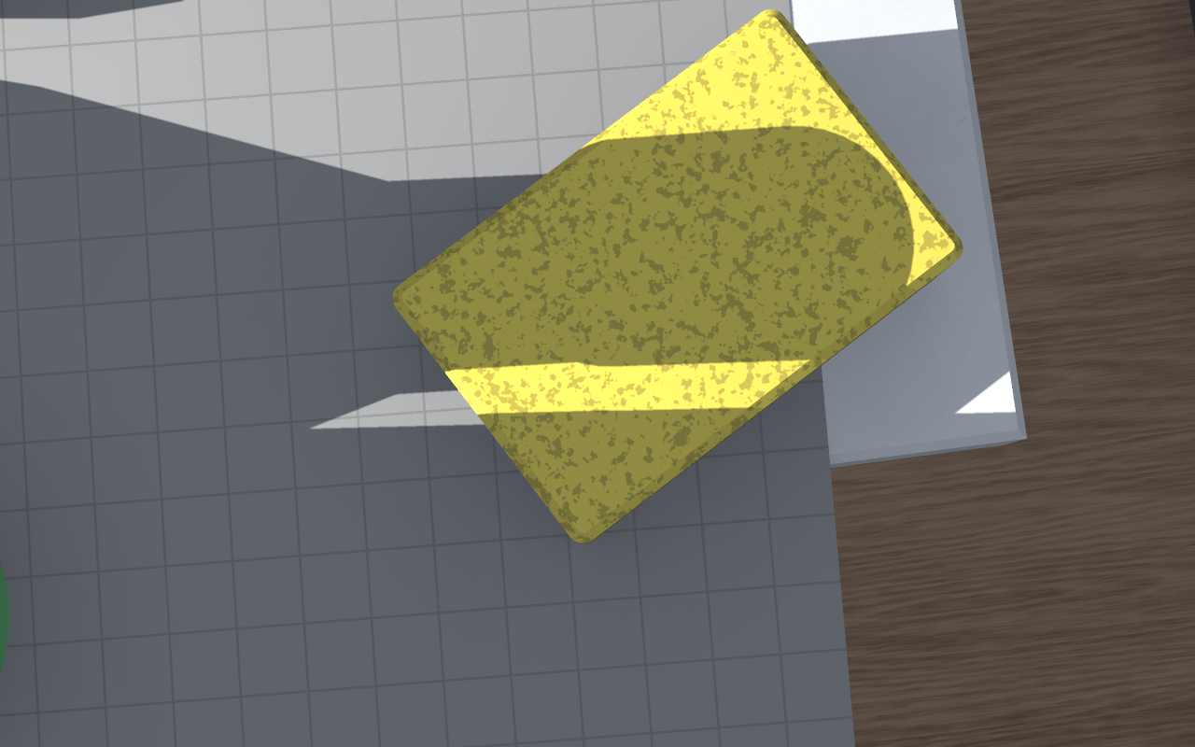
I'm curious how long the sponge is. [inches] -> About 3.8 inches.
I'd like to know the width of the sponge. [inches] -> Roughly 2.5 inches.
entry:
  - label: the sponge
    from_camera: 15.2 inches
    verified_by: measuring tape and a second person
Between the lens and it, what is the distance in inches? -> 15.2 inches.
